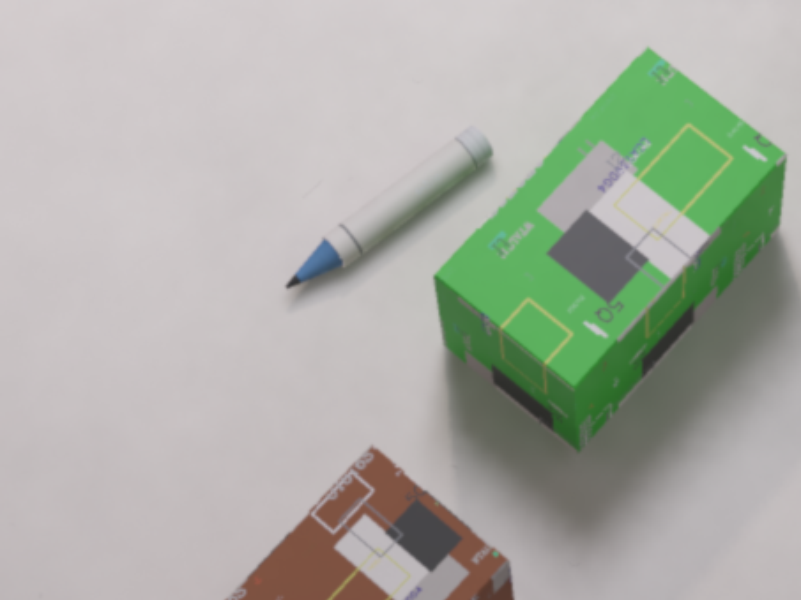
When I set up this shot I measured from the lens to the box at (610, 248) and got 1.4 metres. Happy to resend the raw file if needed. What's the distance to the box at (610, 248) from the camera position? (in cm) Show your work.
Depth = 140.0 cm (your figure)
There's nothing to calculate: the depth is 140.0 cm.
